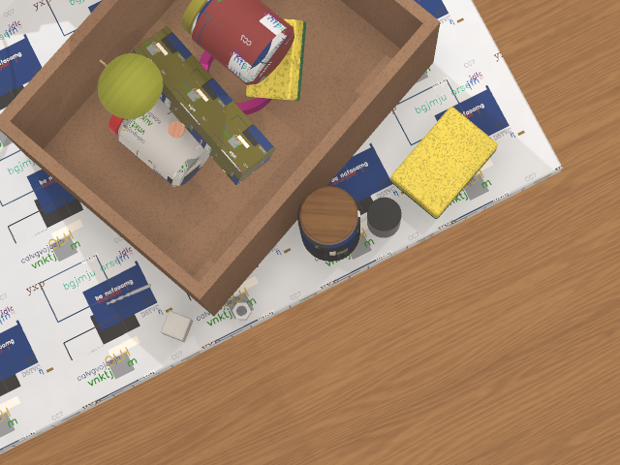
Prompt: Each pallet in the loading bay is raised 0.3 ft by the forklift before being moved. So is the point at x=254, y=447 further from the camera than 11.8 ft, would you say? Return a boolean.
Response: False

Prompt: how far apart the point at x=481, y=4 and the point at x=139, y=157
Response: ~3.3 ft

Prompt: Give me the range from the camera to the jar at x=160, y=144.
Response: The depth is 6.1 ft.

